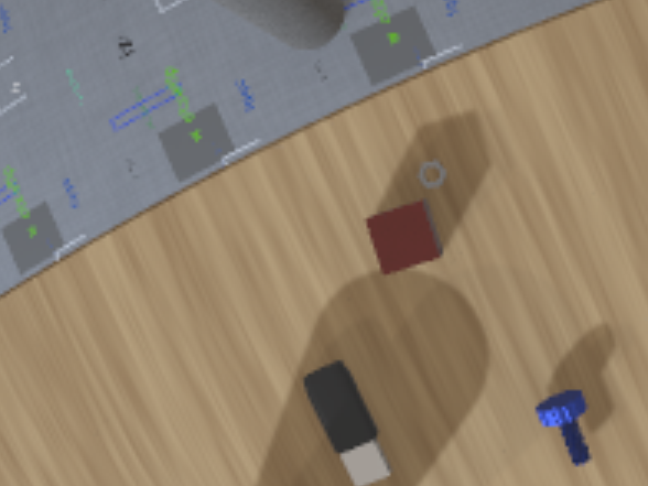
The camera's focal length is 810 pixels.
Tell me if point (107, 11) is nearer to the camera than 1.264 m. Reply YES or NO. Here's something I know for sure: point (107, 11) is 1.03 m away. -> YES
